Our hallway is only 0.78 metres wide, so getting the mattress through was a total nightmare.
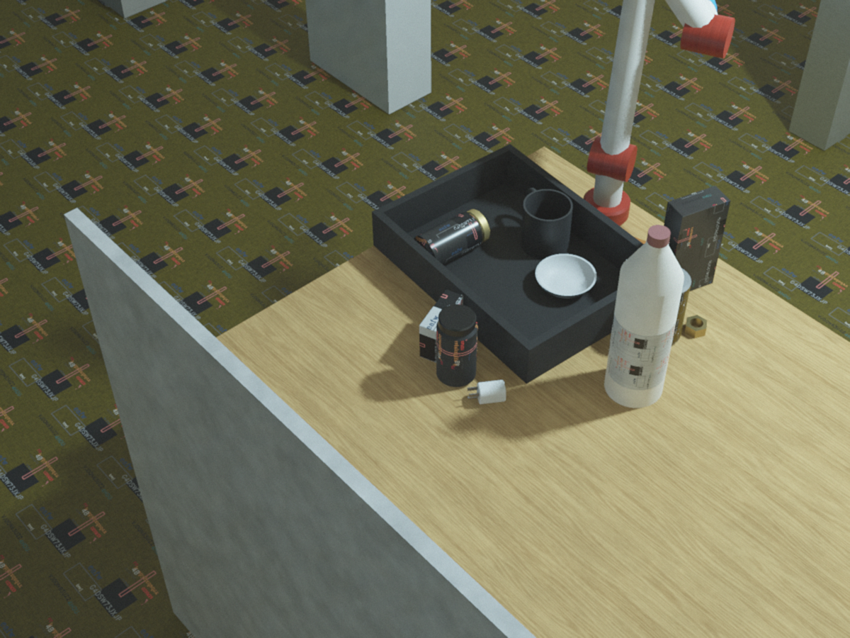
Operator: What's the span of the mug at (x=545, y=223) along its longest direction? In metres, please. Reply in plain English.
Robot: Roughly 0.12 metres.
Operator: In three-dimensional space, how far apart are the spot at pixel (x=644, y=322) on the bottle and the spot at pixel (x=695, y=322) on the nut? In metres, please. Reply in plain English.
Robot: I'd say 0.27 metres.
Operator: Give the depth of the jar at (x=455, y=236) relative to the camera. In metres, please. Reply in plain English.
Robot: 2.07 metres, roughly.
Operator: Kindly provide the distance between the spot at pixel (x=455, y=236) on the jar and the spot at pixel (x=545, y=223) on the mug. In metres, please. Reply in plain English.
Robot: 0.15 metres or so.
